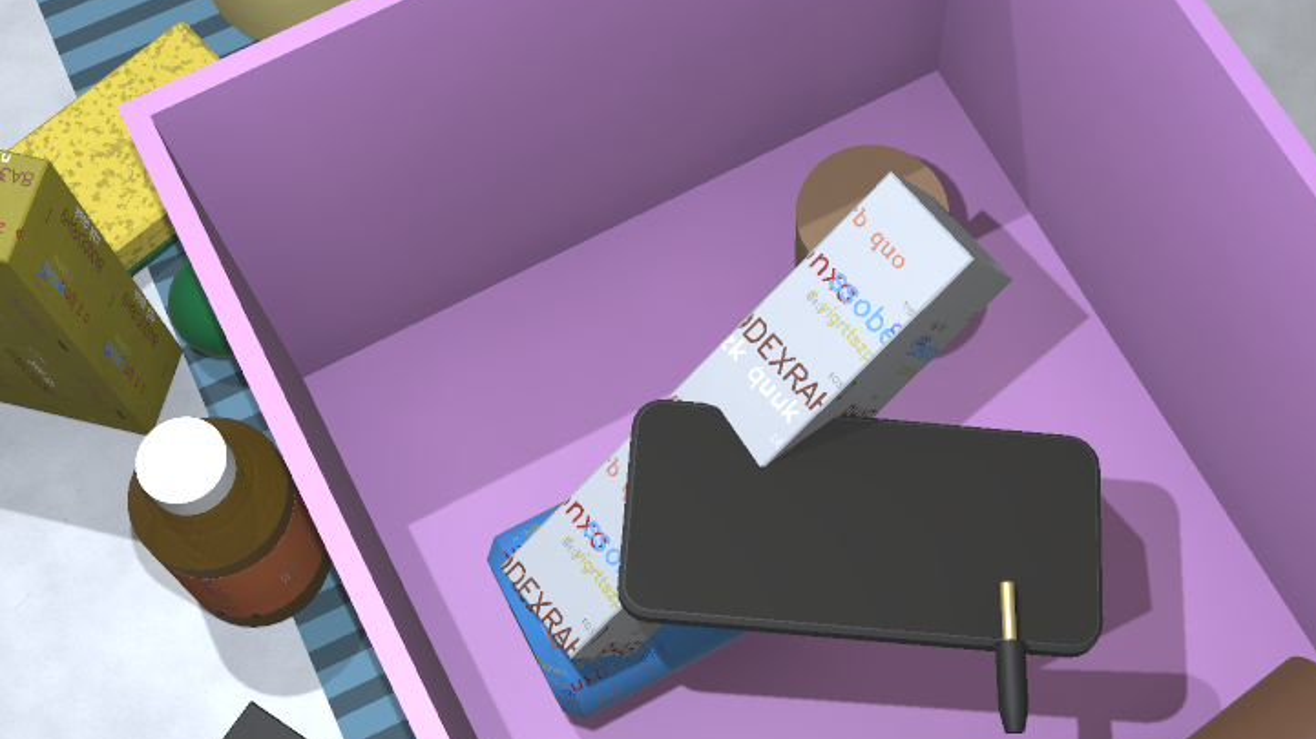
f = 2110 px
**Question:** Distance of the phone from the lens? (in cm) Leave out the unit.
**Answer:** 63.8

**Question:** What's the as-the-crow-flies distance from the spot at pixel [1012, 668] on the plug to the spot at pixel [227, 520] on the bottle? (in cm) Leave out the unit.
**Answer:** 26.9

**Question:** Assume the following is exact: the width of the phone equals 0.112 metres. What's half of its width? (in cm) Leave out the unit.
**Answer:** 5.6

